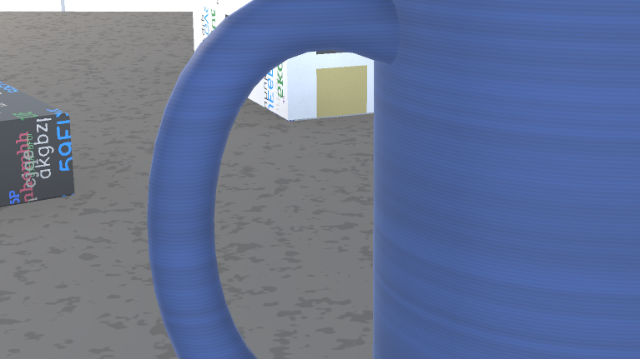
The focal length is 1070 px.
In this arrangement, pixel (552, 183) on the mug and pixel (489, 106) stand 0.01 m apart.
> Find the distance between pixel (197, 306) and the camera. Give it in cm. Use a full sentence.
The distance from the camera to pixel (197, 306) is 11.8 cm.
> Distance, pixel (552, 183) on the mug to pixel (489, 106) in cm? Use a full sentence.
The distance from pixel (552, 183) on the mug to pixel (489, 106) is 1 cm.
